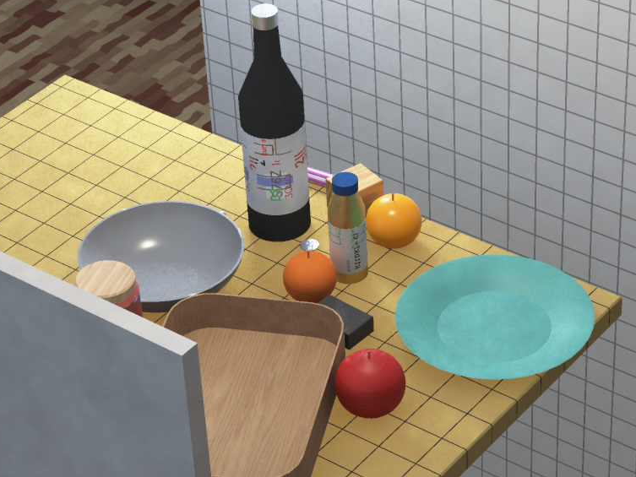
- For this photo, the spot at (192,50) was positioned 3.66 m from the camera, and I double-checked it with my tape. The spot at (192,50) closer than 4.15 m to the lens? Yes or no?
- yes
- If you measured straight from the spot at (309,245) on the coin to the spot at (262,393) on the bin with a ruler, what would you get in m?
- 0.21 m
